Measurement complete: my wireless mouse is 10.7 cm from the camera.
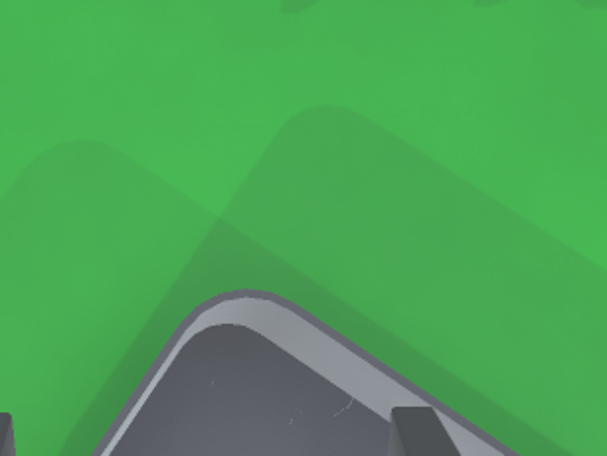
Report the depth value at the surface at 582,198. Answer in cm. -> 34.3
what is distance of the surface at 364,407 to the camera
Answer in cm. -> 31.4
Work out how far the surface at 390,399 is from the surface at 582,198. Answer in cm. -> 12.2
